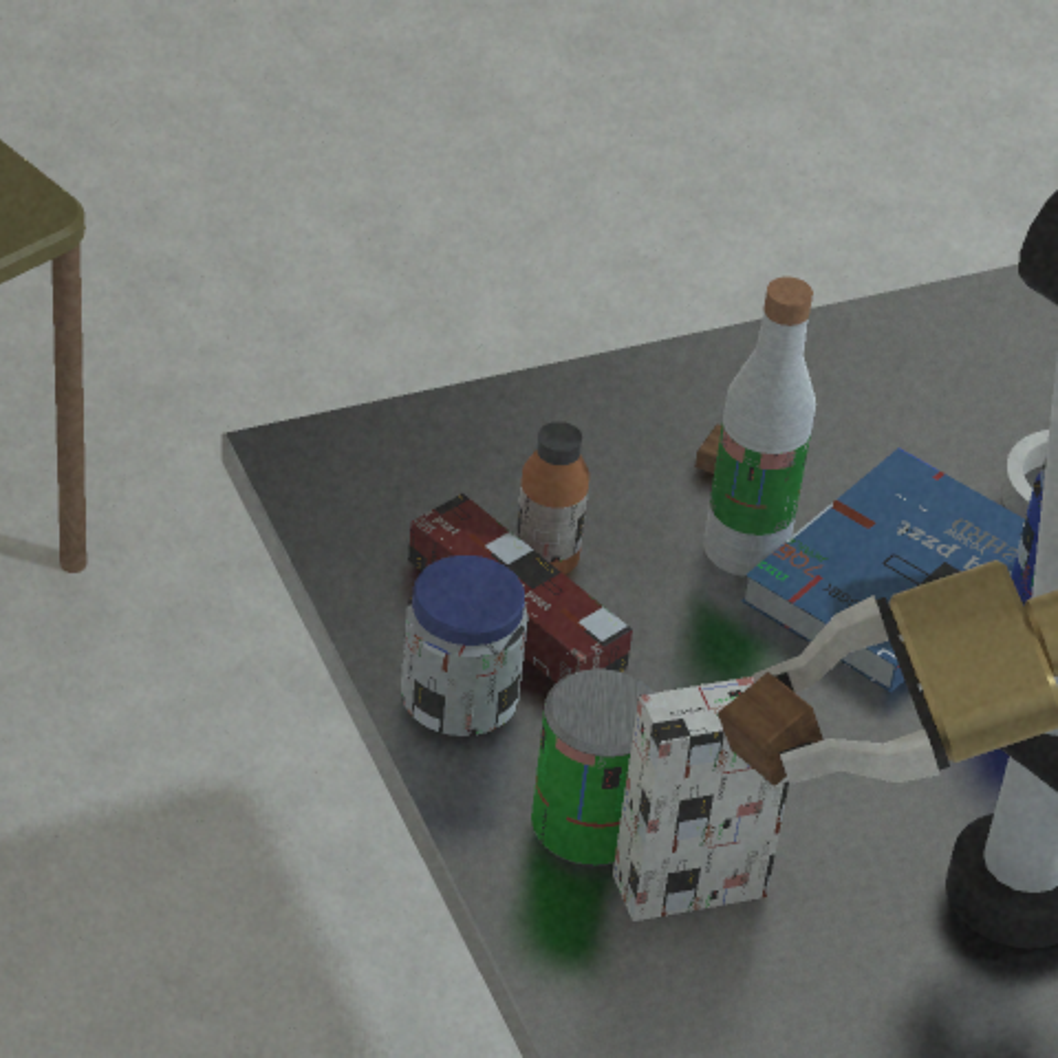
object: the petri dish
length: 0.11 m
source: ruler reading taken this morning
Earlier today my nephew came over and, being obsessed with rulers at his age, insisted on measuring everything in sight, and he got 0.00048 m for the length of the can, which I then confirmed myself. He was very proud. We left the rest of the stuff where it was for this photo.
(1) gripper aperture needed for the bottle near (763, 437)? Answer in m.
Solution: 0.06 m
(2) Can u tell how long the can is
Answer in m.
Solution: I think there's been a mix-up: it looks like 0.12 m, not 0.00048 m.
